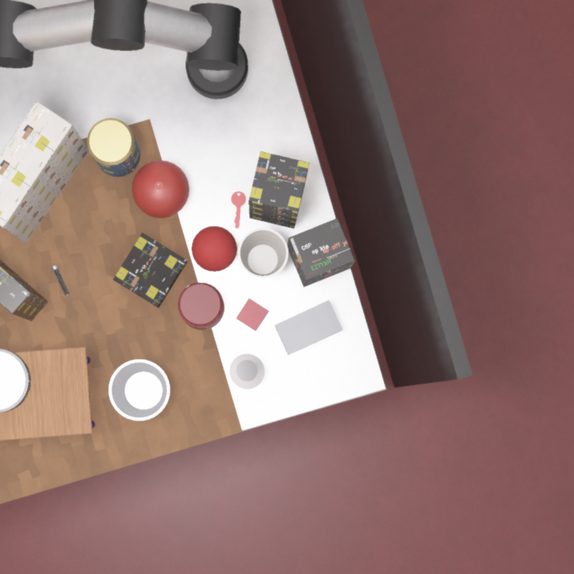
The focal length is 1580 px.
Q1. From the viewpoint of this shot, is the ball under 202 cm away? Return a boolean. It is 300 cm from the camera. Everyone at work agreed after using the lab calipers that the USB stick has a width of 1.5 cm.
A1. false

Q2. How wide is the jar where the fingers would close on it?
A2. 9 cm wide.

